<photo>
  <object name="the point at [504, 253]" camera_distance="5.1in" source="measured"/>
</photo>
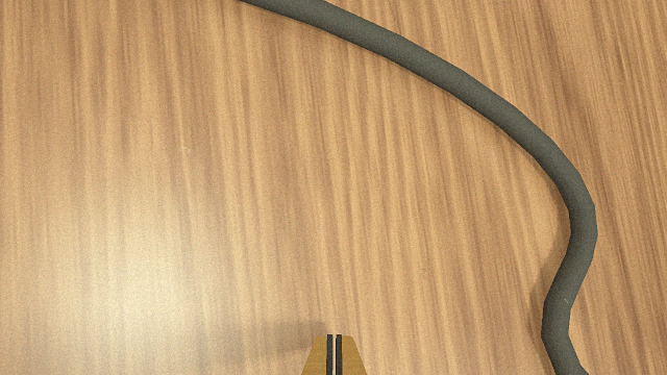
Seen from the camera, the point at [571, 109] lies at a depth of 5.7in.
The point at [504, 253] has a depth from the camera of 5.1in.
